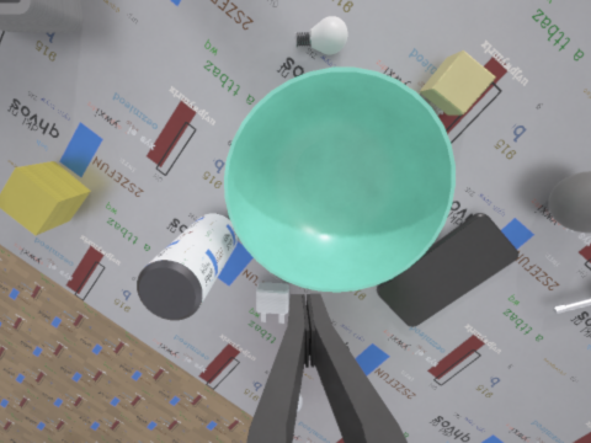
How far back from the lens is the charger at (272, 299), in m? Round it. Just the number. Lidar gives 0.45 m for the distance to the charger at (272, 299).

0.45

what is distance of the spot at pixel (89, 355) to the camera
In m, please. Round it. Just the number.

1.74

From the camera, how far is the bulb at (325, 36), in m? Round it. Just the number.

0.34

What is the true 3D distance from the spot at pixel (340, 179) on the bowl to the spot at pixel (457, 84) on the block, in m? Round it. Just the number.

0.16

